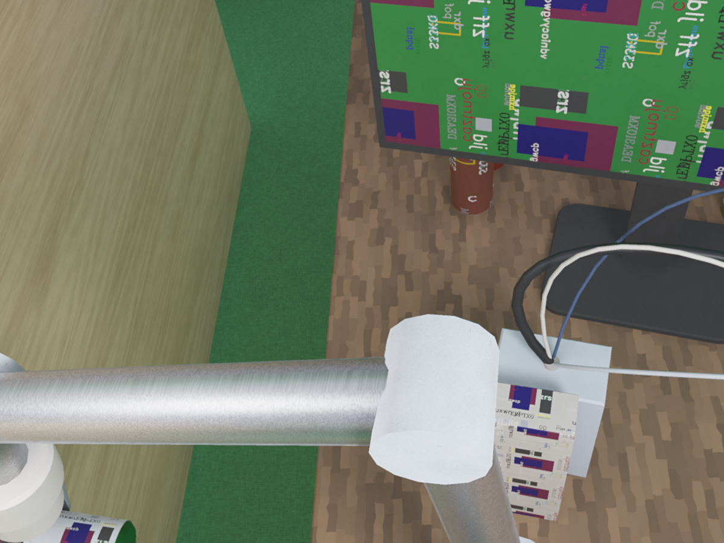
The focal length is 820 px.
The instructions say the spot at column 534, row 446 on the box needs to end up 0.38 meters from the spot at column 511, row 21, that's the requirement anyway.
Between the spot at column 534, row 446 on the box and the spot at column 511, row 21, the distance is 0.378 meters.
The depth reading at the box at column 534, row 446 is 0.679 meters.
